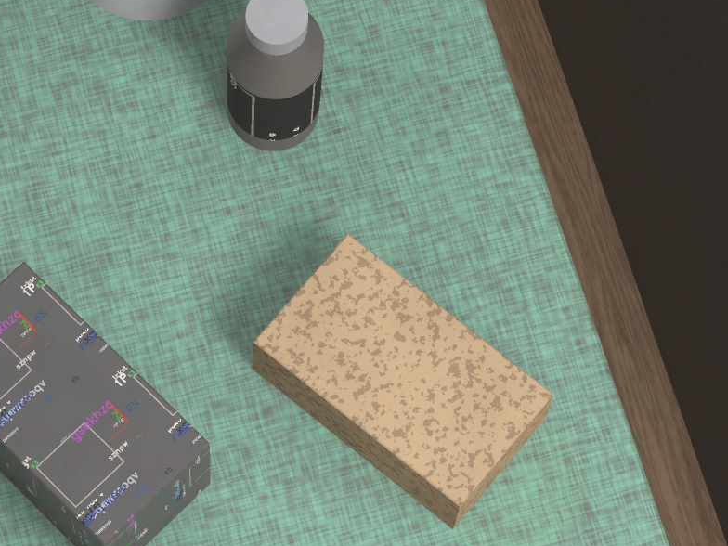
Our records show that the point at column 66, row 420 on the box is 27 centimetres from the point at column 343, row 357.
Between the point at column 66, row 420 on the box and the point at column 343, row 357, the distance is 27 centimetres.
